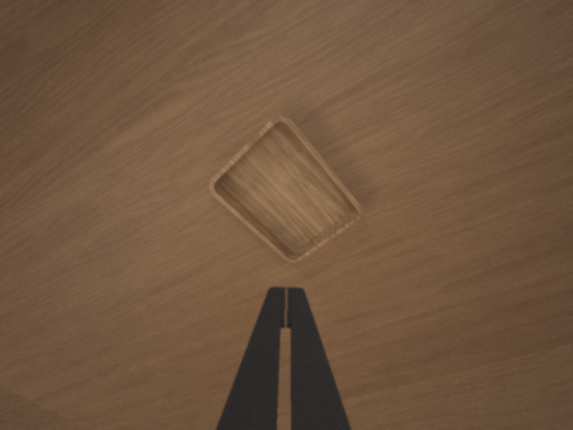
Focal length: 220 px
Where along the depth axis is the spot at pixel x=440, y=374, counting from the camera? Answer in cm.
40.4
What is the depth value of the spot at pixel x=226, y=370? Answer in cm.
39.9
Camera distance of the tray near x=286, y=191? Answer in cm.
24
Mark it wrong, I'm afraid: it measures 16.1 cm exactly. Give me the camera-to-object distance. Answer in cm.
16.1
